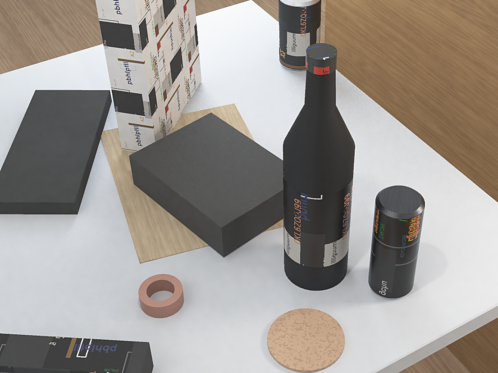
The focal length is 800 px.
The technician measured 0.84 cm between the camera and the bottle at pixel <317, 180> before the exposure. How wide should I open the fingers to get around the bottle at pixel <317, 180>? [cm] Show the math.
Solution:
0.84 cm can't be right, so I'll go by the picture.
Depth ≈ 84.1 cm
Edge pixels: (283, 167), (353, 167)
Size in pixels = 353 - 283 = 70 px
True size = depth * size in pixels / focal length = 84.1 * 70 / 800 = 7.4 cm
